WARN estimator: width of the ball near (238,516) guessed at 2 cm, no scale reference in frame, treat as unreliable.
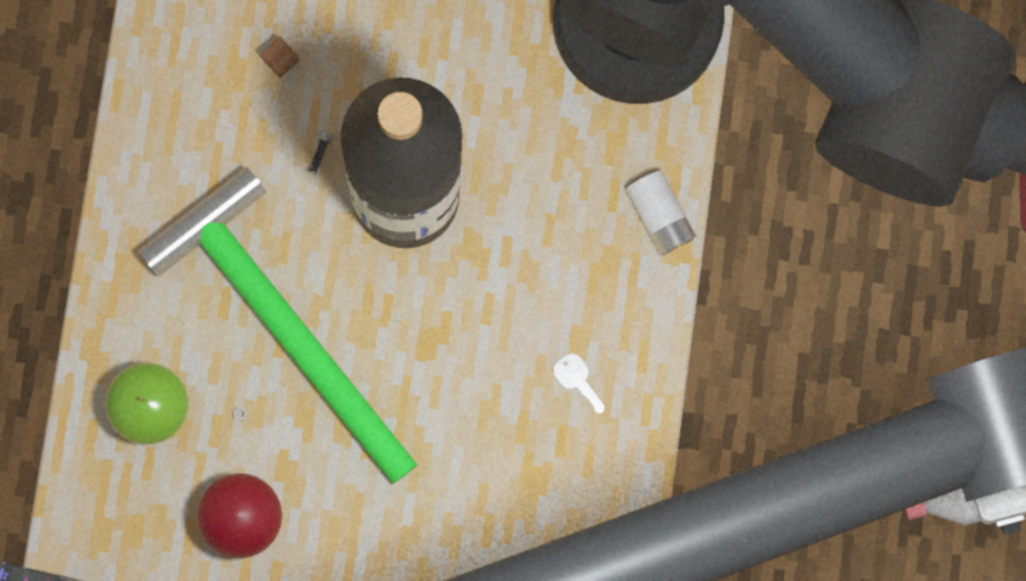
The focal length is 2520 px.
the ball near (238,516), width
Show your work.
Depth ≈ 195.1 cm
Opposite edges: (196, 516), (281, 516)
Apparent span = 281 - 196 = 85 px
Actual span = depth · apparent span / focal length = 195.1 · 85 / 2520 = 6.6 cm
